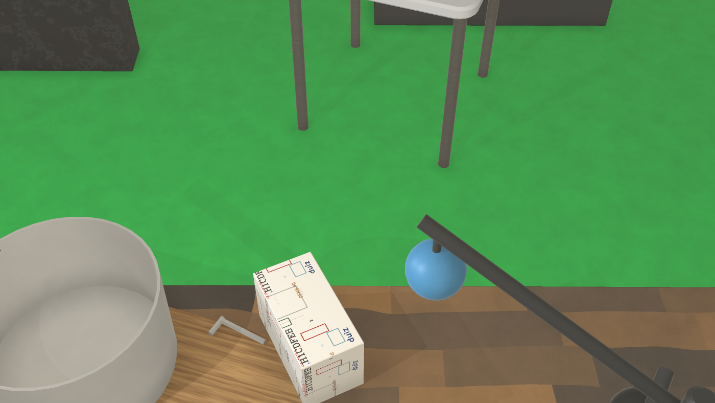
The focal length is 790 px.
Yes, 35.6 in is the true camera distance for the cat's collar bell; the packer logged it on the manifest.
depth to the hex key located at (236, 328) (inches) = 33.3
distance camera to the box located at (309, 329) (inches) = 29.9
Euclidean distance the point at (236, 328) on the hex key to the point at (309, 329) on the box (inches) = 4.8
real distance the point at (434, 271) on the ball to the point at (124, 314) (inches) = 24.2
